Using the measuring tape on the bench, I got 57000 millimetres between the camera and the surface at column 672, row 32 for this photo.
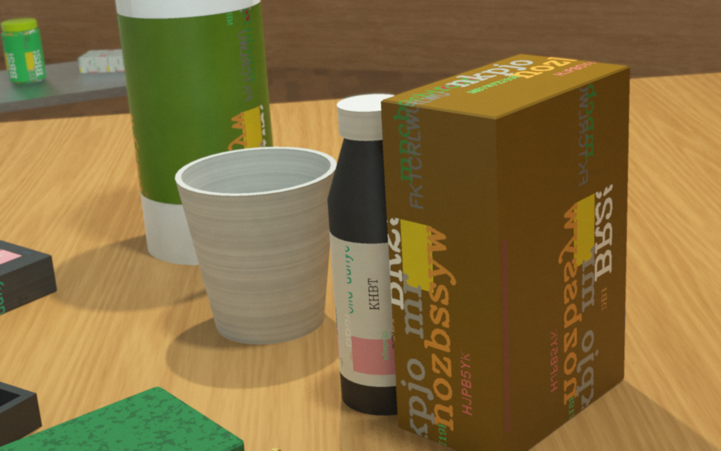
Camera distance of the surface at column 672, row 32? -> 57000 millimetres can't be right. It looks like about 3694 millimetres.
